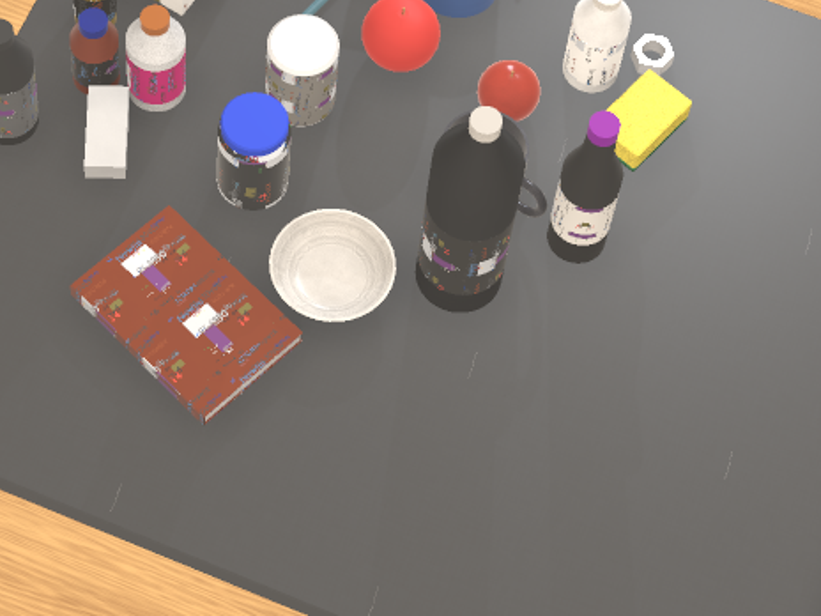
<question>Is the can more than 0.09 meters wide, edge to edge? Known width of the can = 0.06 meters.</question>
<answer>no</answer>
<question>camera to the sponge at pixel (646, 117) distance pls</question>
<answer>approx. 2.36 meters</answer>
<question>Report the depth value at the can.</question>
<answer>approx. 2.31 meters</answer>
